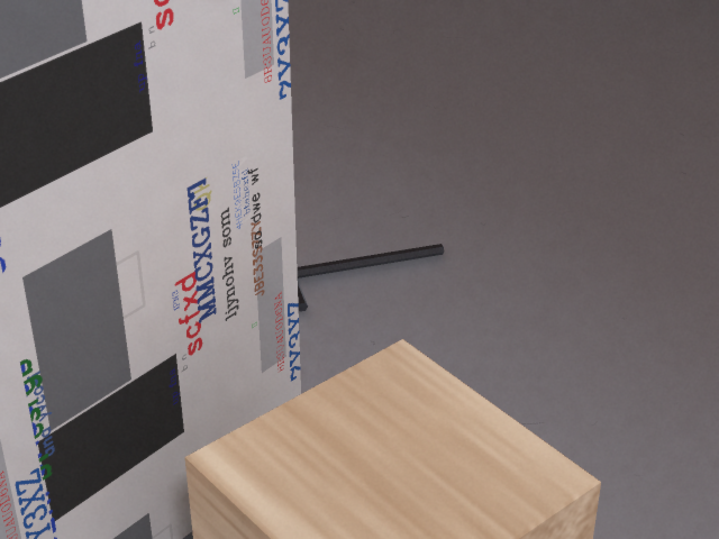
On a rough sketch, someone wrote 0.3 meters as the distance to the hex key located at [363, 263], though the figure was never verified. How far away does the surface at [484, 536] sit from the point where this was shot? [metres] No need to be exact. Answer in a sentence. Along the camera's viewing axis, the surface at [484, 536] is 0.24 meters out.
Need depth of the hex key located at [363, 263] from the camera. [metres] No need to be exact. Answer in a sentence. The camera sees the hex key located at [363, 263] at a depth of 0.4 meters.
